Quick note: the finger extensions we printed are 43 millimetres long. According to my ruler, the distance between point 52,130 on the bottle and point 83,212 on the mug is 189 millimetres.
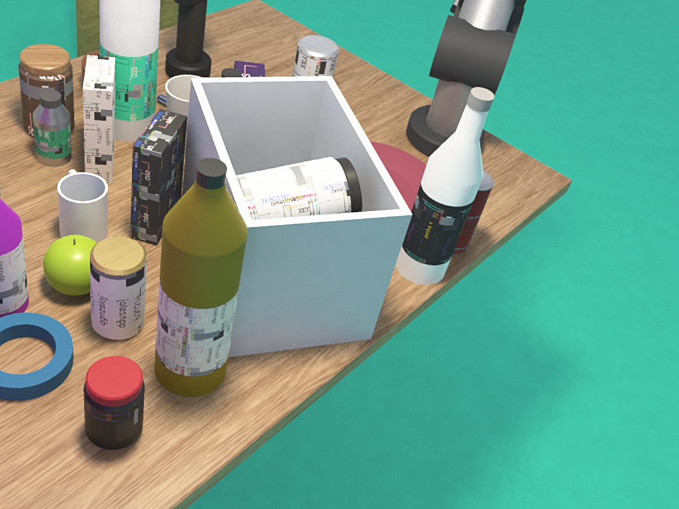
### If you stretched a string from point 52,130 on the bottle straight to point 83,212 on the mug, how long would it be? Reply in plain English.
The distance from point 52,130 on the bottle to point 83,212 on the mug is 189 millimetres.

